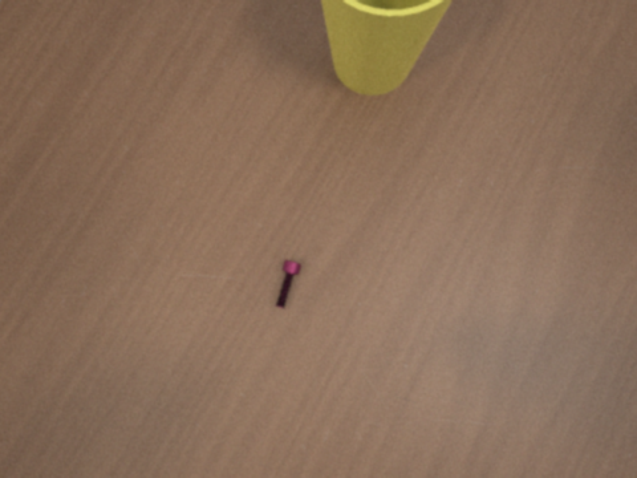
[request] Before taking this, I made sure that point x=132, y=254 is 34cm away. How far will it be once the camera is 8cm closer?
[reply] 26cm
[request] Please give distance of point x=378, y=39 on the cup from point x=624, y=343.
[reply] 26.2cm
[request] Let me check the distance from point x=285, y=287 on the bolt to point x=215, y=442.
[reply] 11.7cm
